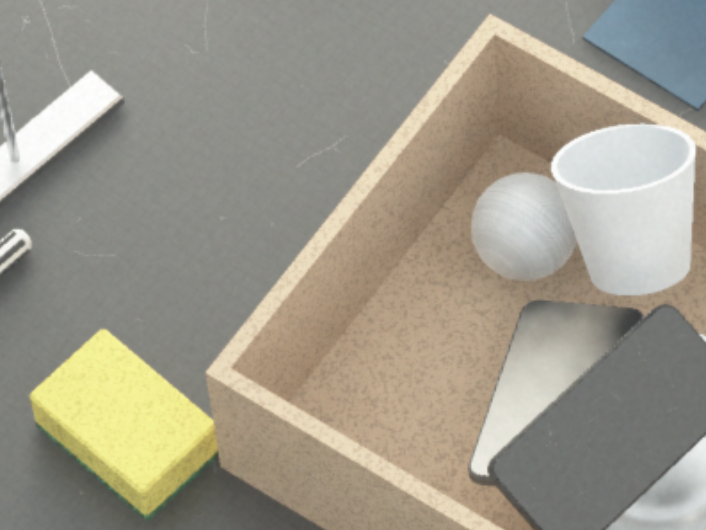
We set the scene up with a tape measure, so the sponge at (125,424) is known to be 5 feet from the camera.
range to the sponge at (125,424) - 5 feet
